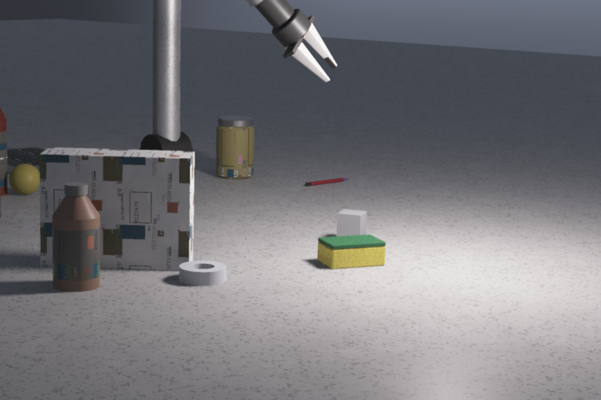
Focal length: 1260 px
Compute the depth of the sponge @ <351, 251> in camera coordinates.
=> 1.81 m.
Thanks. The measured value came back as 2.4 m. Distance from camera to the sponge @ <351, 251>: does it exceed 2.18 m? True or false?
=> True.
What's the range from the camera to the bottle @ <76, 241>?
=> 2.17 m.
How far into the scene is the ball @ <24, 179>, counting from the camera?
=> 2.99 m.
